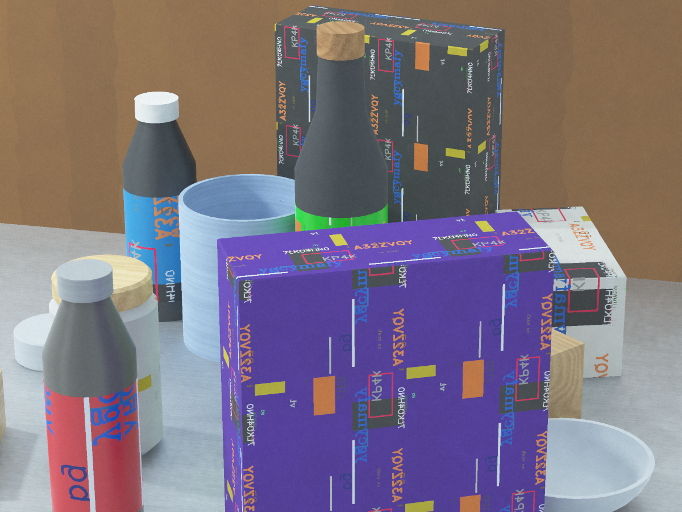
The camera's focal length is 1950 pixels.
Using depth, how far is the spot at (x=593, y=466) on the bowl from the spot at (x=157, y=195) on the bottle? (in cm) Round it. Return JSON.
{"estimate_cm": 37}

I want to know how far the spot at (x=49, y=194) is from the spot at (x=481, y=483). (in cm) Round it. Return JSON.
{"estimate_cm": 88}

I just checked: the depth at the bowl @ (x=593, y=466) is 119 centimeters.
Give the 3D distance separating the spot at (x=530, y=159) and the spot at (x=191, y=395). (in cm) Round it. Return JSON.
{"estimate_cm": 54}

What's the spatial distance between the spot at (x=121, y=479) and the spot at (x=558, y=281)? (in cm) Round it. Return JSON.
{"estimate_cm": 35}

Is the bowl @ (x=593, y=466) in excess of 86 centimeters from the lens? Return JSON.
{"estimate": true}

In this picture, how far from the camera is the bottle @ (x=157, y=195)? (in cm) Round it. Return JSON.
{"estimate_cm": 137}

